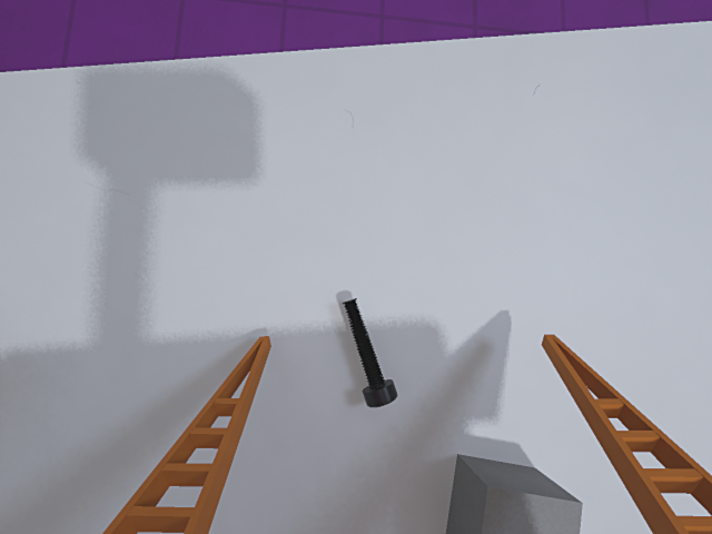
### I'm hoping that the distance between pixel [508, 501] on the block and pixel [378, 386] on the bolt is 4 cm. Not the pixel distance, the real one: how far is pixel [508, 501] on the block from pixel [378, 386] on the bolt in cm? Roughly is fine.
5 cm

